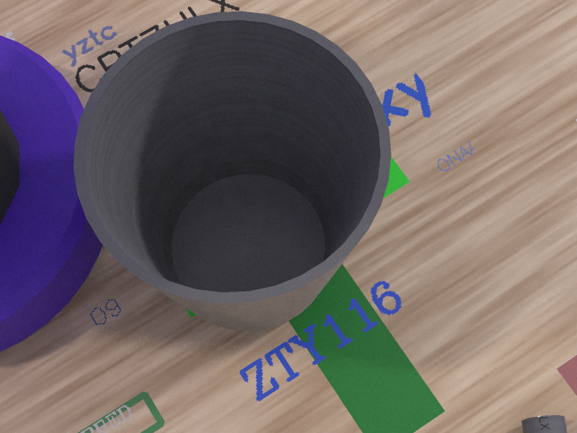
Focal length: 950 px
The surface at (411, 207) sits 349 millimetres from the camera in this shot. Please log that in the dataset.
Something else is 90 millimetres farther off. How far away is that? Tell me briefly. It works out to 439 millimetres.
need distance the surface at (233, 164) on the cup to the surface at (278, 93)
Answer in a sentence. Going straight from the surface at (233, 164) on the cup to the surface at (278, 93) covers 49 millimetres.
